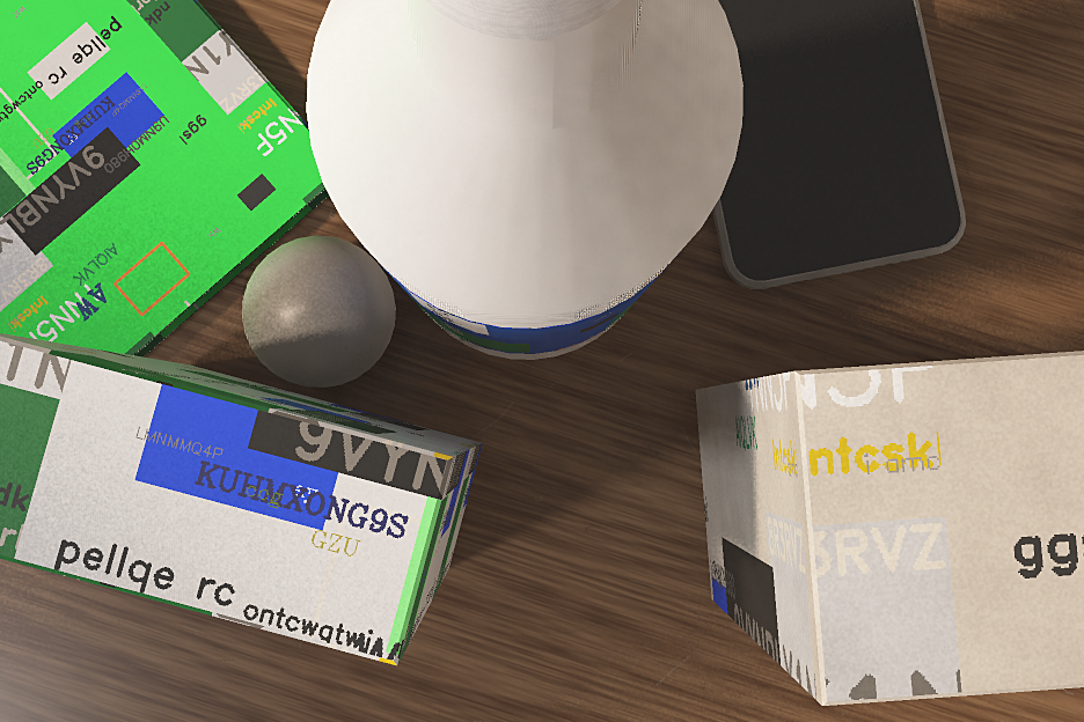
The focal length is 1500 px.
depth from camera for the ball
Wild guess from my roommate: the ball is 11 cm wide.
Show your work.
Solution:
Actual size ≈ 4.2 cm
Endpoints: (242, 311), (395, 311)
Size in pixels = 395 - 242 = 153 px
Depth = focal length × actual size / size in pixels = 1500 × 4.2 / 153 = 41.2 cm
